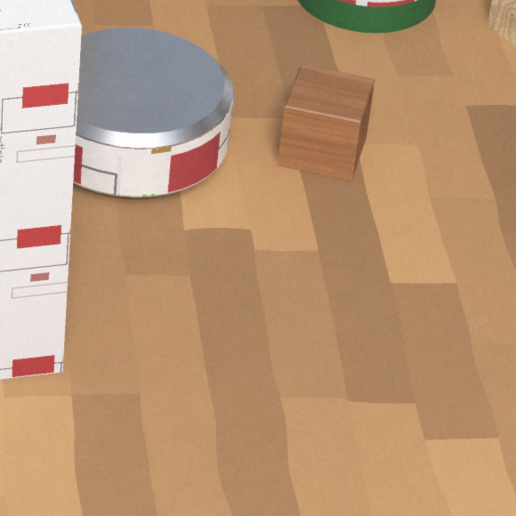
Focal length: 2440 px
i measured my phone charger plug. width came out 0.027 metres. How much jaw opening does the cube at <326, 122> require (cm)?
About 3.5 cm.

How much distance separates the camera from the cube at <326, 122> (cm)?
About 103.5 cm.

